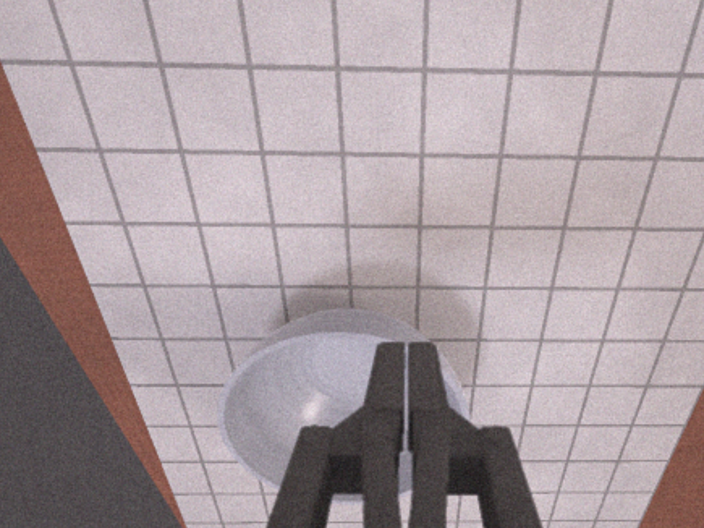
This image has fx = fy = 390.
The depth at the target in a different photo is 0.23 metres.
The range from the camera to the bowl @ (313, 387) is 0.236 metres.
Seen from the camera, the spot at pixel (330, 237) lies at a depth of 0.19 metres.
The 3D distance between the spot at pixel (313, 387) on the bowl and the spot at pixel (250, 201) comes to 0.112 metres.
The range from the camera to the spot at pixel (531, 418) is 0.238 metres.
